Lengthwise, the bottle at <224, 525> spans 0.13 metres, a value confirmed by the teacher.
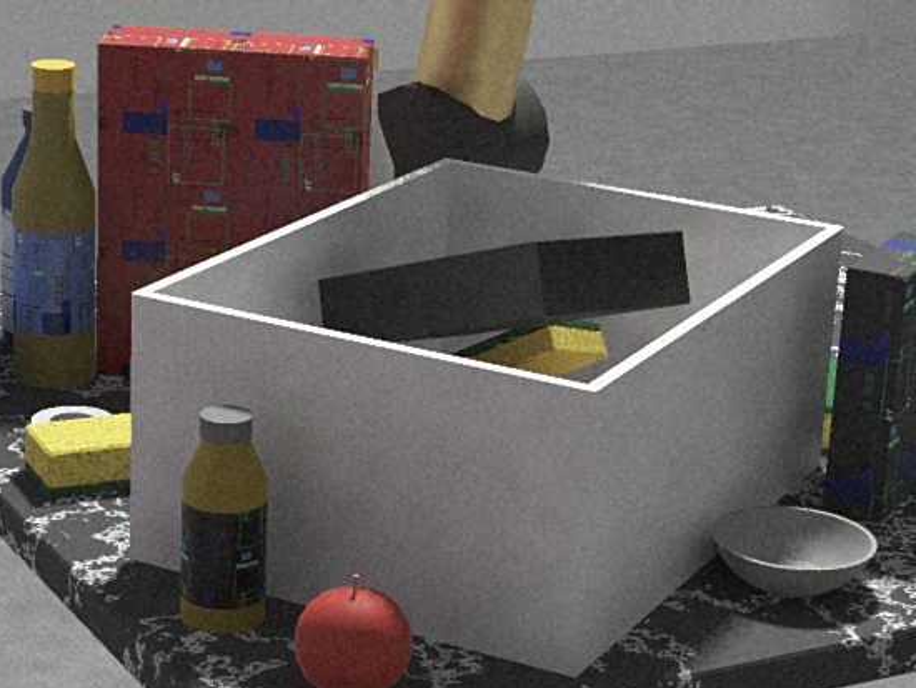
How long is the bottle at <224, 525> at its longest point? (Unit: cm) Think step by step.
Real span ≈ 13.0 cm (as stated)
So the length is 13.0 cm.
